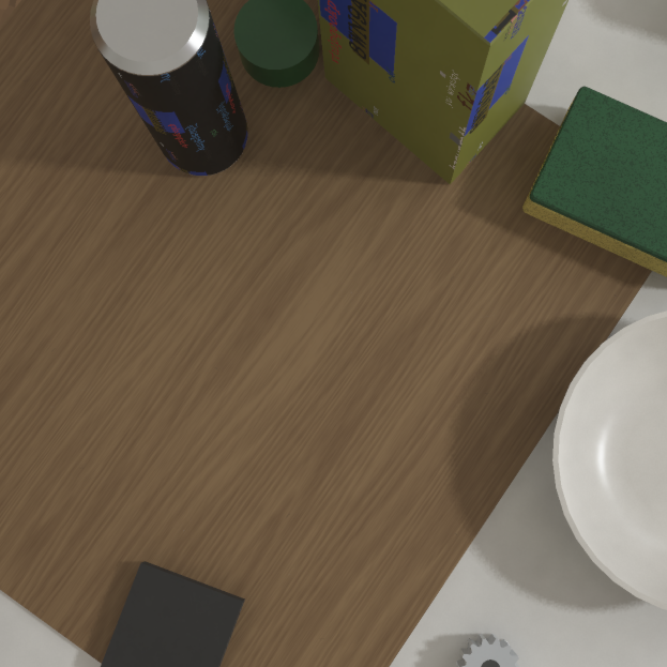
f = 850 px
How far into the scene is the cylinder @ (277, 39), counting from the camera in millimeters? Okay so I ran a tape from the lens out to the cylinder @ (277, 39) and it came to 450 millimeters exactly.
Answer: 450
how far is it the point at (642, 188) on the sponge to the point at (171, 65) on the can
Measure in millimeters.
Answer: 236
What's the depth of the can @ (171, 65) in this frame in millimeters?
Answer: 344
